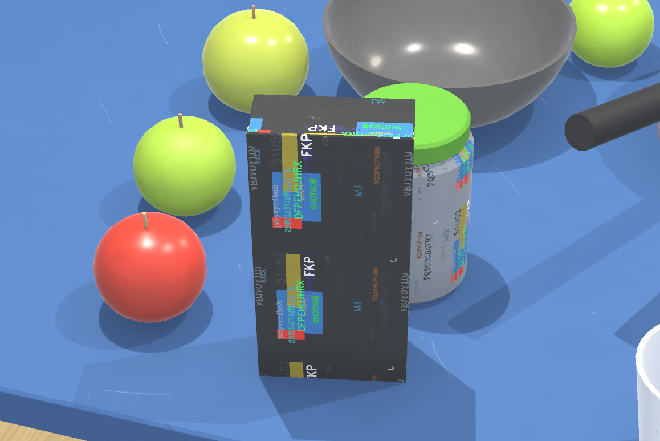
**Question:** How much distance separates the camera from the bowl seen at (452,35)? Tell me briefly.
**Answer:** Looks like 1144 mm.

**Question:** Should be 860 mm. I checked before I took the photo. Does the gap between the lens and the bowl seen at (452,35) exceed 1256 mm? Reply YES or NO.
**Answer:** NO

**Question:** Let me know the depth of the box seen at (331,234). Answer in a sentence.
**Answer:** It's 599 mm away.

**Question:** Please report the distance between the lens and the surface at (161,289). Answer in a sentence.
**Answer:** That's 653 mm.

